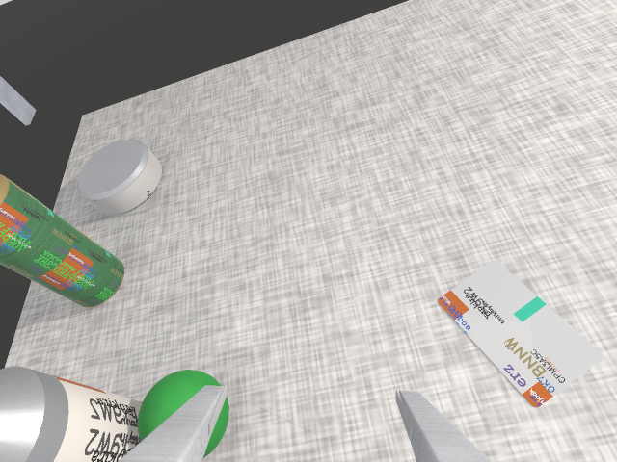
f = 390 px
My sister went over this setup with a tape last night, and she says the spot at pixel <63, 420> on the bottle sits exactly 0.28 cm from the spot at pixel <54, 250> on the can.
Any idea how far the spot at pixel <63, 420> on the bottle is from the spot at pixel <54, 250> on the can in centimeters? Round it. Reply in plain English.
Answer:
Roughly 15 cm. The 0.28 cm figure must have the wrong number or unit.
